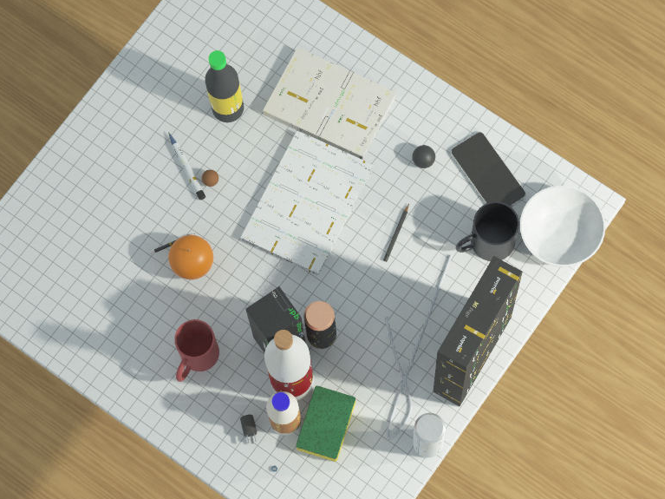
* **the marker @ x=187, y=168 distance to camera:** 11.1 ft
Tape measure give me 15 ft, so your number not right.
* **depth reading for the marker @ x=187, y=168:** 15 ft
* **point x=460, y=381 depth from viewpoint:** 13.6 ft
